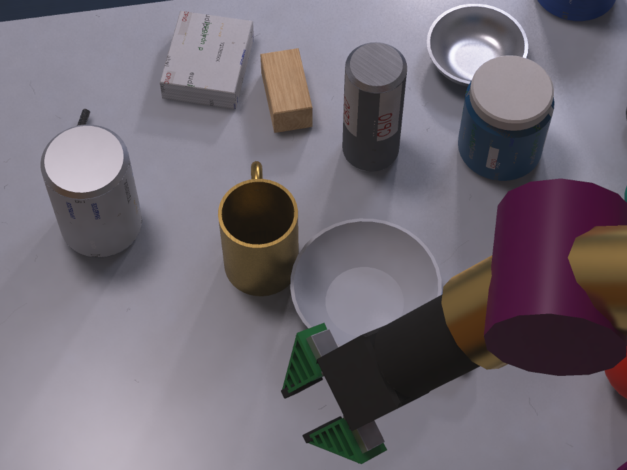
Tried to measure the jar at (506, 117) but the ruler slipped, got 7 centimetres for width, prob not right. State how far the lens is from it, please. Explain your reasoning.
Actual size: about 7.7 cm
Edges: (463, 107), (548, 128)
Size in the image = sqrt((548 - 463)^2 + (128 - 107)^2) = 88 px
Focal length: about 1360 px
Distance = focal length * actual size / size in the image = 1360 * 7.7 / 88 = 119.0 cm
